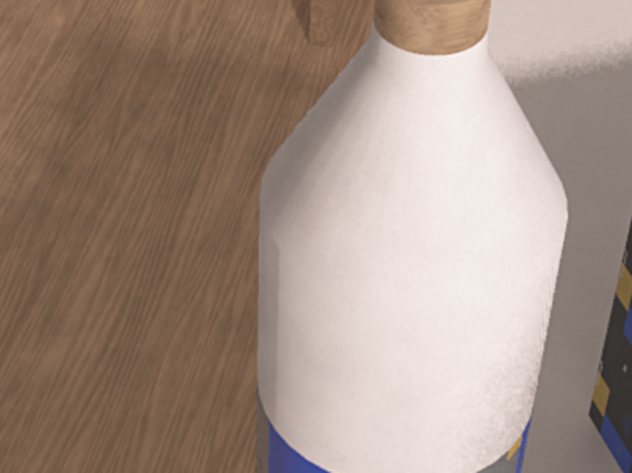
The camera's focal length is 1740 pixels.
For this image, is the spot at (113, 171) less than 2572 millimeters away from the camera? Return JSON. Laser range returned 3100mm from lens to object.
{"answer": false}
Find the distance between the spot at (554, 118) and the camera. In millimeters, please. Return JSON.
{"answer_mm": 1231}
